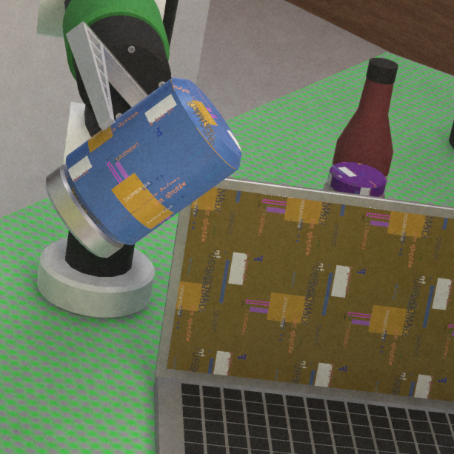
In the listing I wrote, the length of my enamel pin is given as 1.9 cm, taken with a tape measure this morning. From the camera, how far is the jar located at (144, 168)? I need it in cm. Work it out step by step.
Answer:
Actual span ≈ 11.8 cm
Endpoints: (66, 226), (219, 112)
Span in pixels = √((219 − 66)² + (226 − 112)²) = 191 px
Focal length ≈ 1620 px
Distance = focal length × actual span ÷ span in pixels = 1620 × 11.8 ÷ 191 = 100.1 cm
